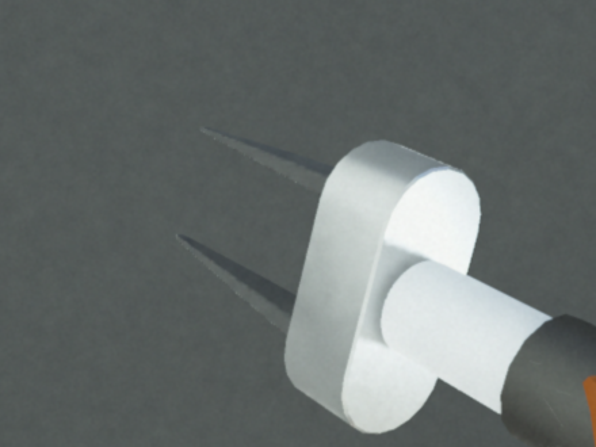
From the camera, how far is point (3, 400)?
84.1 centimetres

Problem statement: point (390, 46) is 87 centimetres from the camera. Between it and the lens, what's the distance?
87 centimetres

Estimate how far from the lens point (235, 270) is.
59.4 centimetres

